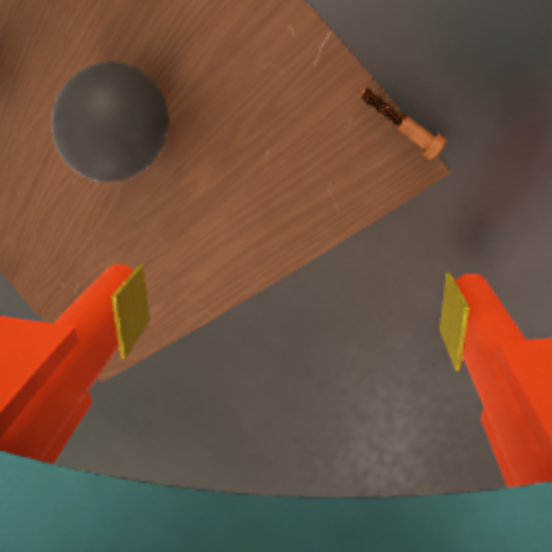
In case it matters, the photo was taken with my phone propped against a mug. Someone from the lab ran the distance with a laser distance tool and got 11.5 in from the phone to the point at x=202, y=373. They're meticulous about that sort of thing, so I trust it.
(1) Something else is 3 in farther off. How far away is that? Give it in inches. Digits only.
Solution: 14.5
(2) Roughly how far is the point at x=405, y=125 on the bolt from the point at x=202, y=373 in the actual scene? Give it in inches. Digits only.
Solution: 7.8
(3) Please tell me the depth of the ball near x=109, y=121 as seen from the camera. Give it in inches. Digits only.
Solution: 6.1
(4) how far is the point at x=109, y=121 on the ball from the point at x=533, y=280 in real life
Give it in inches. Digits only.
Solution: 6.1
